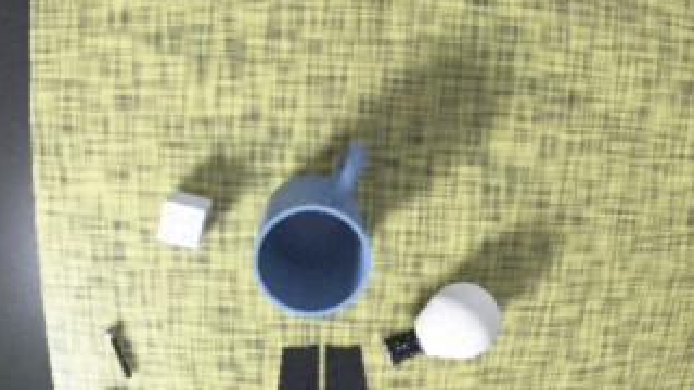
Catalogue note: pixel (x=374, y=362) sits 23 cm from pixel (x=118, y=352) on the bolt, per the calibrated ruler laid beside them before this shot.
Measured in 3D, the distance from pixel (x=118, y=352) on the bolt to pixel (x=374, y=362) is 23 cm.
